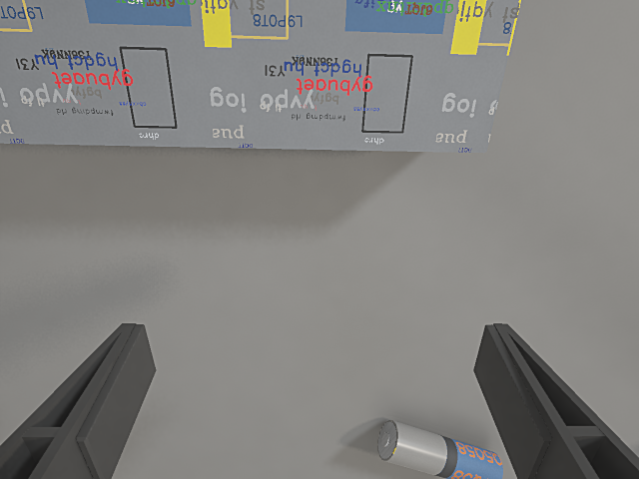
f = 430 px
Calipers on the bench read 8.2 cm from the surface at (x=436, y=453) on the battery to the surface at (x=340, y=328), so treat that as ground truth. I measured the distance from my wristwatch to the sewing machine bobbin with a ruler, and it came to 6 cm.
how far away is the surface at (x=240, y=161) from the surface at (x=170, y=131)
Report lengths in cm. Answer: I get 3.7 cm.
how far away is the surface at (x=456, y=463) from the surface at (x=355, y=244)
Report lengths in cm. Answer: Straight line: 12.6 cm.
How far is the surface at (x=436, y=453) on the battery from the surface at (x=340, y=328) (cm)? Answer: 8.2 cm
